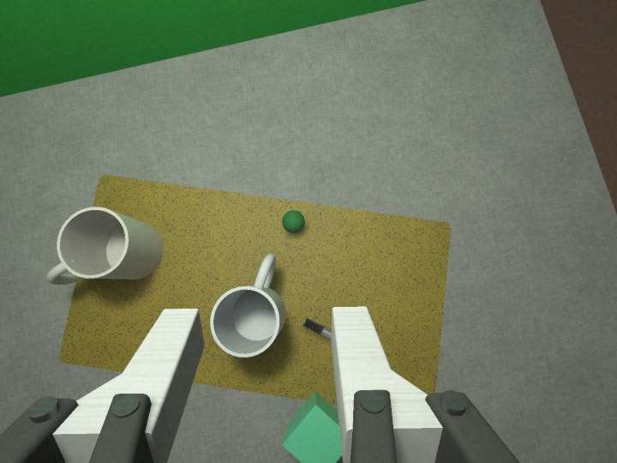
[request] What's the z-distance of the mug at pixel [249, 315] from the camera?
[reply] 44 centimetres.
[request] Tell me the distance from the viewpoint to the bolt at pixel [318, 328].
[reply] 42.7 centimetres.
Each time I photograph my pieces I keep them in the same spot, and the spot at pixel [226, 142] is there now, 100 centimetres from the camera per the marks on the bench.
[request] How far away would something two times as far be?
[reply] 200 centimetres.
